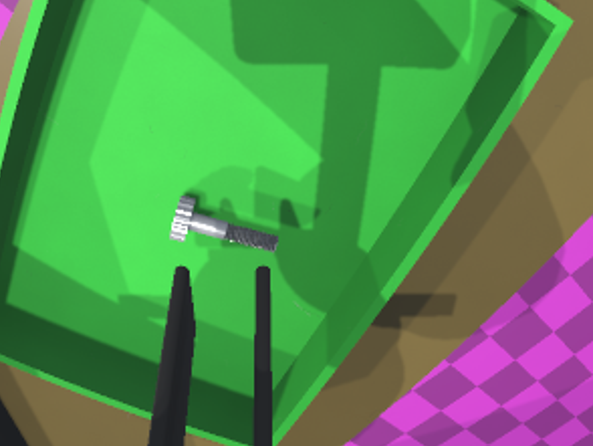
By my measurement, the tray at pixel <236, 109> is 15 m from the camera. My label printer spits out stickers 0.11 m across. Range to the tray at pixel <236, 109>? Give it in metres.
Roughly 0.175 m. The 15 m figure must have the wrong number or unit.
